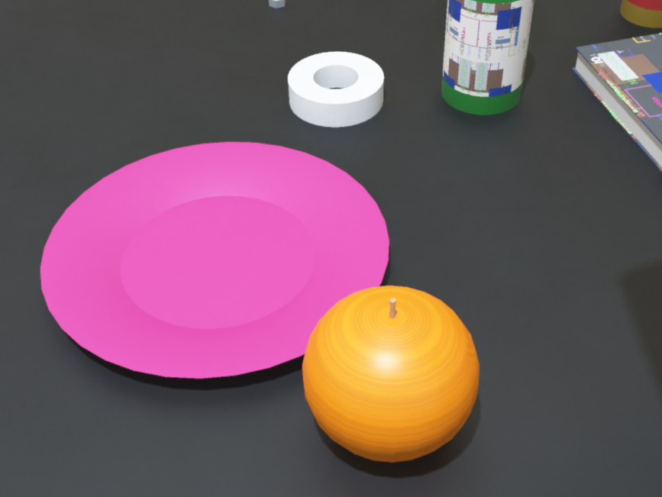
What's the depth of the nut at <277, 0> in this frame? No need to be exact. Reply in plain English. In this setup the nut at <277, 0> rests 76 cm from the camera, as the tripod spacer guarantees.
I'll go with the given 76 cm.
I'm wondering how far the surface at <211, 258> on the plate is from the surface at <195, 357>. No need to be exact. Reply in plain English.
I get 8 cm.
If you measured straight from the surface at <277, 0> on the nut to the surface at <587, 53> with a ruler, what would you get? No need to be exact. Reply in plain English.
I get 25 cm.
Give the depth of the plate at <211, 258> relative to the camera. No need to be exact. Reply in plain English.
It's 54 cm away.
